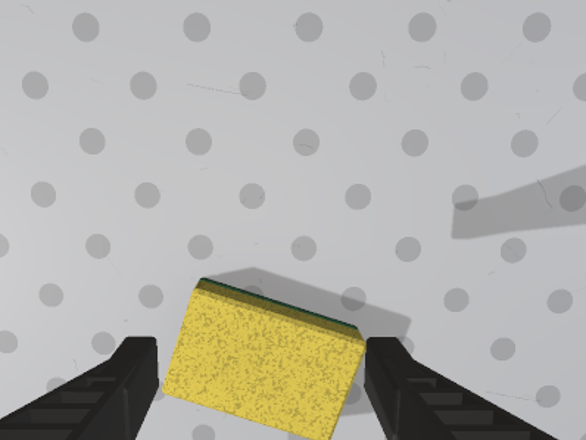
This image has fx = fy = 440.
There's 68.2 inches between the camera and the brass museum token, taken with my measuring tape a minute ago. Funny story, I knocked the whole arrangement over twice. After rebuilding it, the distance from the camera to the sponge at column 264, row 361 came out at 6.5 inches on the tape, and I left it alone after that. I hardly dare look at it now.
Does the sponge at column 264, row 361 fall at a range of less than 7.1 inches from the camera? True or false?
true
